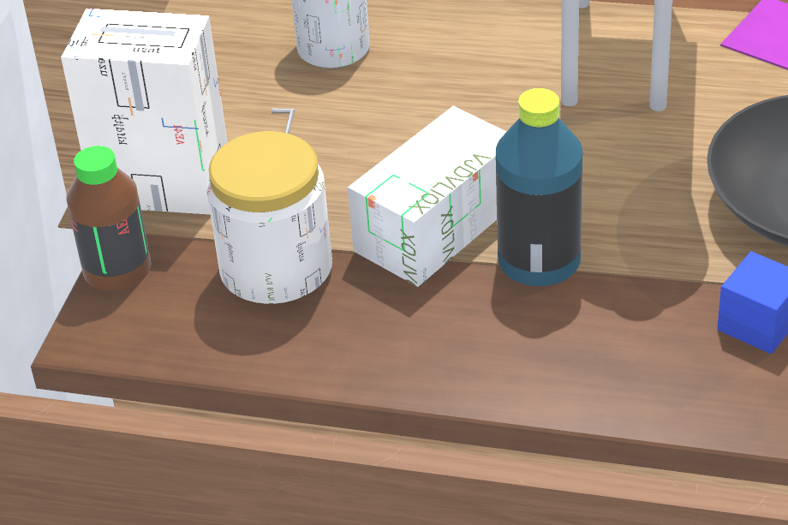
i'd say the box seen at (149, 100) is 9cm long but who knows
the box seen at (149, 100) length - 17cm
